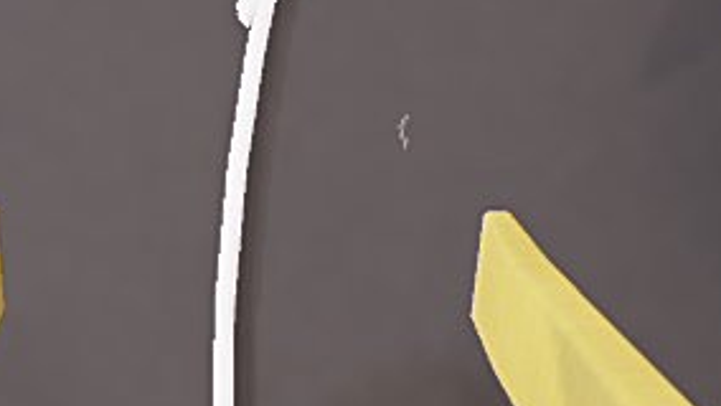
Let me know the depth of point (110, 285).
Somewhere near 214 mm.

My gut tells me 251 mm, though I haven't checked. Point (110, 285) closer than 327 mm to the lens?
yes

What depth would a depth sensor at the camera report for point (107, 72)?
Roughly 225 mm.

